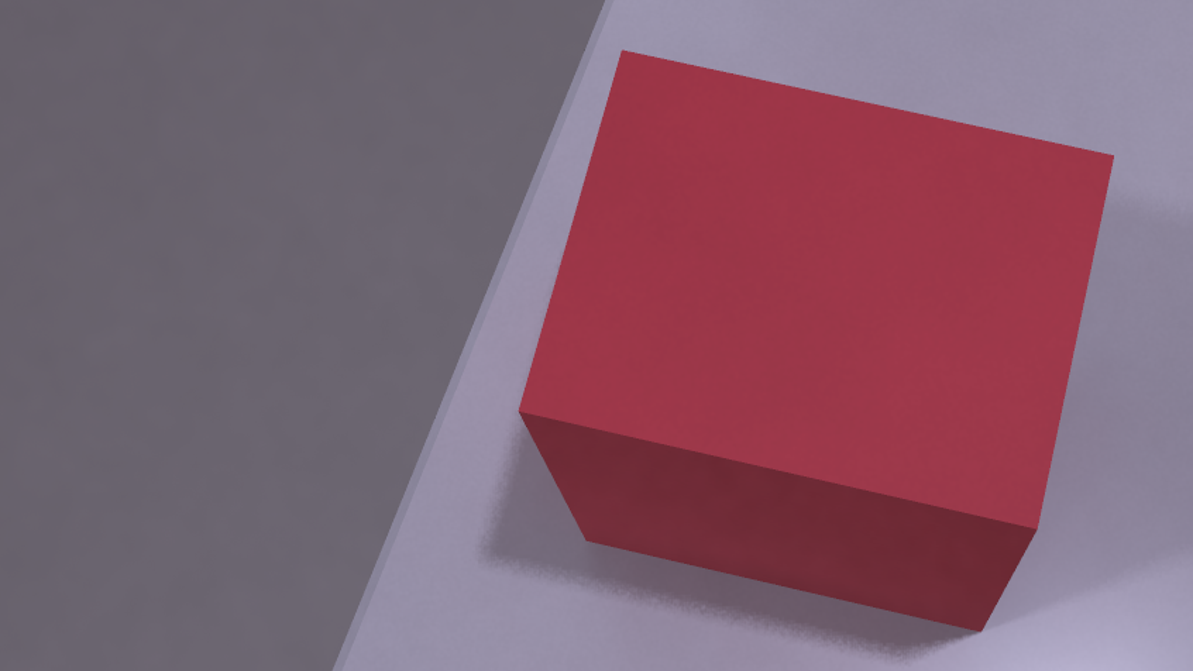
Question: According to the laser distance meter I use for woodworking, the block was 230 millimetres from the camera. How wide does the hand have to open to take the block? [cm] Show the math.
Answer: Distance = 23.0 cm (your figure)
Opposite edges: (553, 287), (1063, 397)
Span in pixels = √((1063 - 553)² + (397 - 287)²) = 522 px
Focal length ≈ 1900 px
Real span = distance × span in pixels / focal length = 23.0 × 522 / 1900 = 6.3 cm
